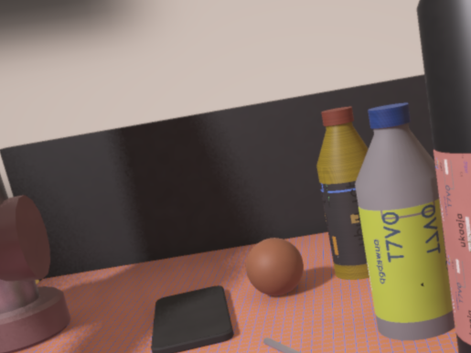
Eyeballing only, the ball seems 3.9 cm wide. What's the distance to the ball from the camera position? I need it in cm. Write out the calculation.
Real size ≈ 5.4 cm
Edges: (246, 266), (303, 266)
Apparent size = 303 − 246 = 57 px
Focal length ≈ 690 px
Depth = focal length × real size / apparent size = 690 × 5.4 / 57 = 65.4 cm
